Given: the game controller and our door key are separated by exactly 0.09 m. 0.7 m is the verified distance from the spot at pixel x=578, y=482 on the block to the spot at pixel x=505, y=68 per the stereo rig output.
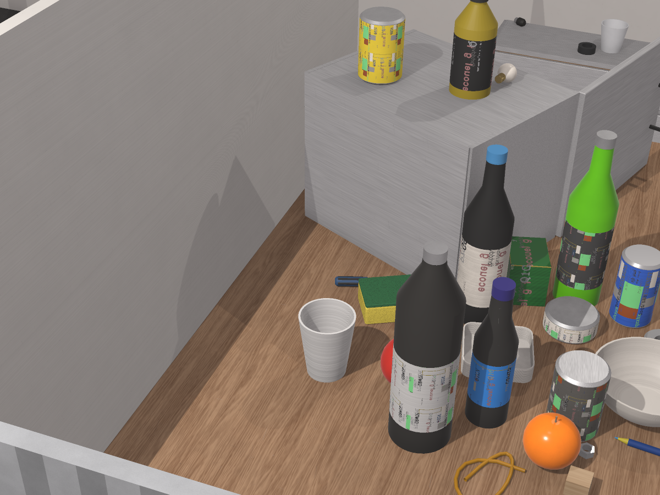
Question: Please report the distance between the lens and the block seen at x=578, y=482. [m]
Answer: 1.27

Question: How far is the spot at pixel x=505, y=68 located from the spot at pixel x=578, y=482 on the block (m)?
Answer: 0.7

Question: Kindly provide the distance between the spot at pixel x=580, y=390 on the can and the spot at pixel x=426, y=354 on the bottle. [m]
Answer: 0.23

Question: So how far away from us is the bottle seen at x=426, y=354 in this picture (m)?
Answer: 1.24

